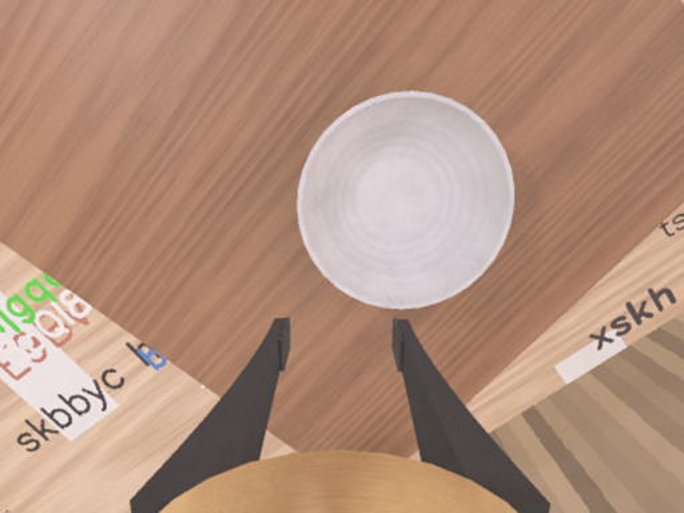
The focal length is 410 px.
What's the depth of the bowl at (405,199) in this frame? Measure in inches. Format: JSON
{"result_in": 11.8}
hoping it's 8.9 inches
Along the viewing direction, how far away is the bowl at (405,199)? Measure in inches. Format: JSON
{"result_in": 11.8}
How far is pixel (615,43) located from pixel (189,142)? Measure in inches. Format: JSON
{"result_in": 11.8}
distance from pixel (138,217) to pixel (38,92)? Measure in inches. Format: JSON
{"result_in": 4}
